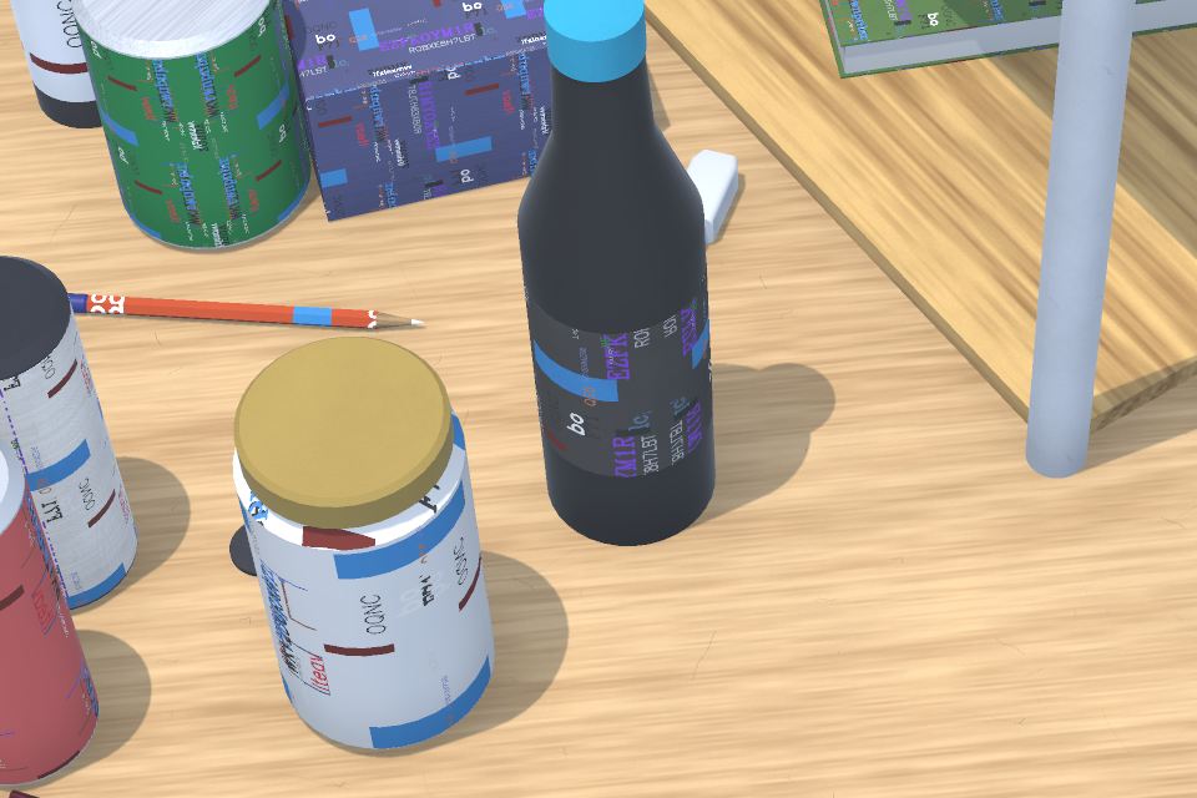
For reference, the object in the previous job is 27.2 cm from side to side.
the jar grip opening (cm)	7.1
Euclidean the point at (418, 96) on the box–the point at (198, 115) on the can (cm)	8.3
